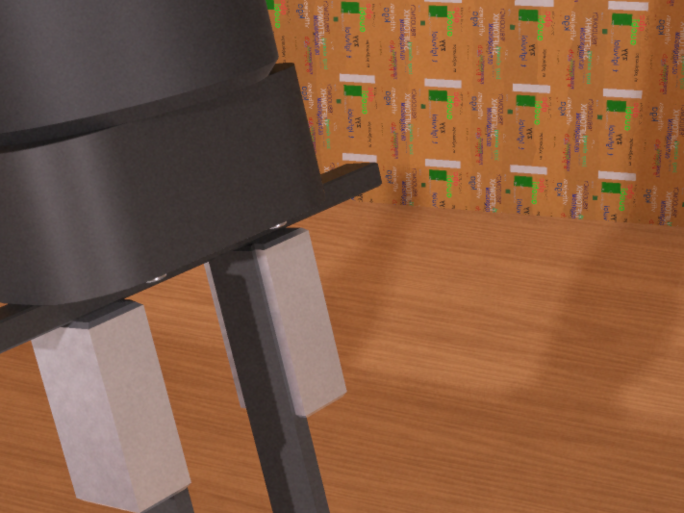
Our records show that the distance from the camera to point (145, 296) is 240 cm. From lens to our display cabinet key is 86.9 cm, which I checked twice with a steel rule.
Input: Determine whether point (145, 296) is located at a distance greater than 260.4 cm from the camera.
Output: Nope
